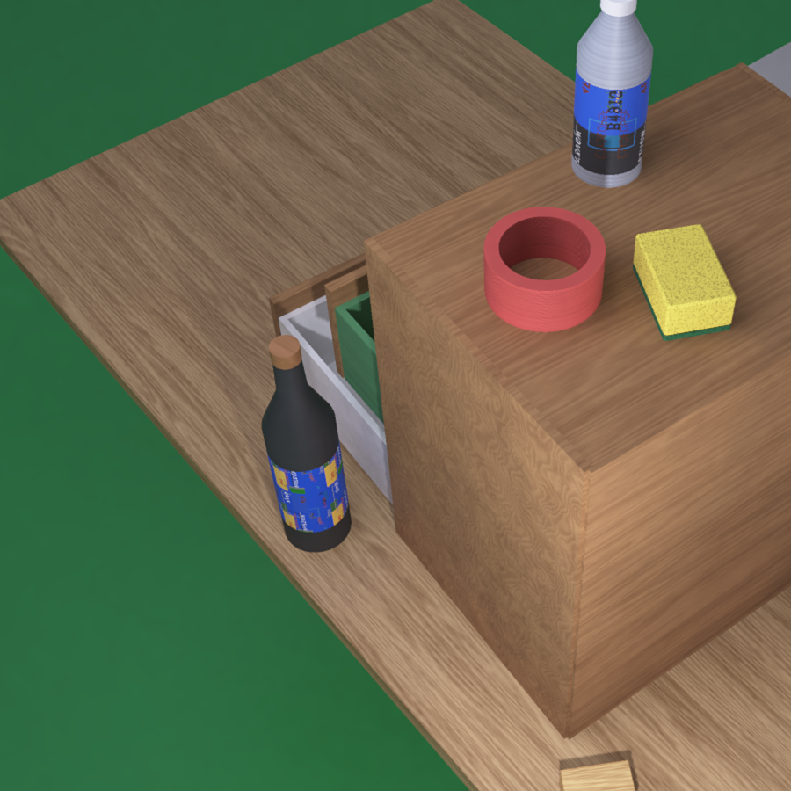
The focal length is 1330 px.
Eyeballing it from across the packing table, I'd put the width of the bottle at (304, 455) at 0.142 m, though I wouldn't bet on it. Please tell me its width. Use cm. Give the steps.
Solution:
Depth ≈ 136.3 cm
Opposite edges: (266, 449), (338, 437)
Span in pixels = √((338 - 266)² + (449 - 437)²) = 73 px
Actual span = depth × span in pixels / focal length = 136.3 × 73 / 1330 = 7.5 cm
